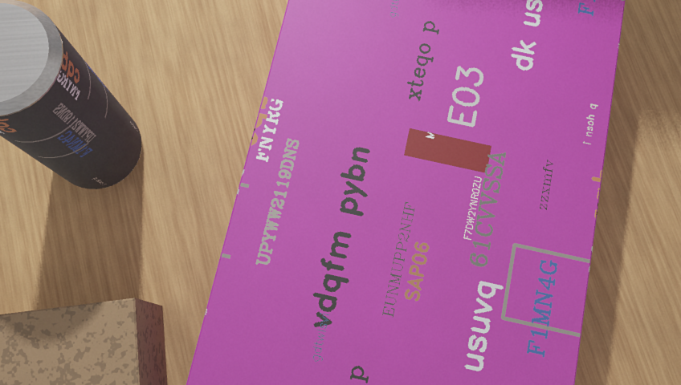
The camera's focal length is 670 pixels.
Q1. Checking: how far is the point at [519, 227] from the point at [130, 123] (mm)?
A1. 223 mm.

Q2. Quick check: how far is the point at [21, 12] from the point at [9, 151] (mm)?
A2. 150 mm.

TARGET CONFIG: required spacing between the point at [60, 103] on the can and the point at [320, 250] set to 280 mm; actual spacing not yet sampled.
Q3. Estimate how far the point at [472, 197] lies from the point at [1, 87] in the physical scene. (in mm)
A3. 224 mm.

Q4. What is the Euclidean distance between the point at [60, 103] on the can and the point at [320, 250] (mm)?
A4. 139 mm.

